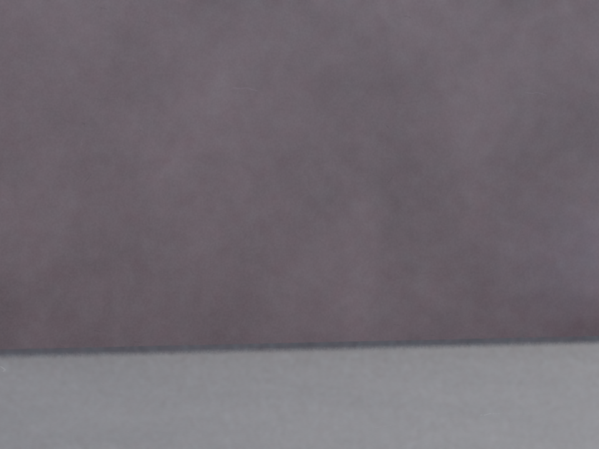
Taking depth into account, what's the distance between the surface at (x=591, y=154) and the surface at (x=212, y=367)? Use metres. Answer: approximately 0.182 m
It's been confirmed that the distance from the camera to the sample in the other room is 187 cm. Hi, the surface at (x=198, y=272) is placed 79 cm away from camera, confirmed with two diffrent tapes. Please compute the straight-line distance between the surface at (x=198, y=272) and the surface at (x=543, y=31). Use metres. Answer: approximately 0.159 m
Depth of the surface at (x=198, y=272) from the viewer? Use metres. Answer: 0.79 m
